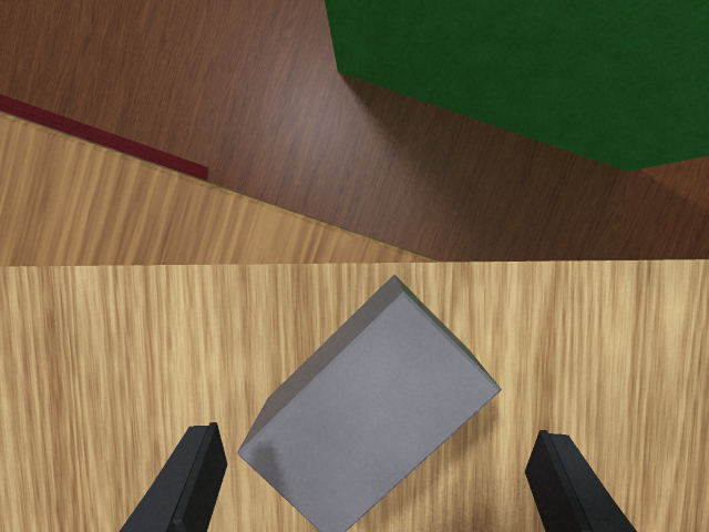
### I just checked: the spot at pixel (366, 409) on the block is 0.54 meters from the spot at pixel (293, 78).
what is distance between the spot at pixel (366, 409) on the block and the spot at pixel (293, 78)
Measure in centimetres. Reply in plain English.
The distance from the spot at pixel (366, 409) on the block to the spot at pixel (293, 78) is 54 cm.

